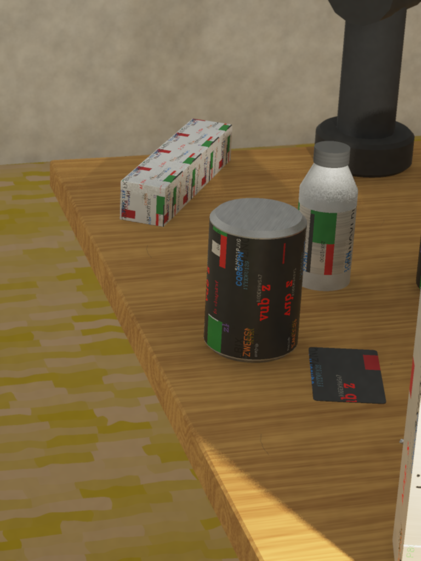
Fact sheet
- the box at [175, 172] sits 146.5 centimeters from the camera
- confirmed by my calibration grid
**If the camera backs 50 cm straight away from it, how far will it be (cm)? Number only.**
196.5

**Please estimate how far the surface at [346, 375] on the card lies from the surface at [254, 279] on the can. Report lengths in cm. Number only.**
10.3

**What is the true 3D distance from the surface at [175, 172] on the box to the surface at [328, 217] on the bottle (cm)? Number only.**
21

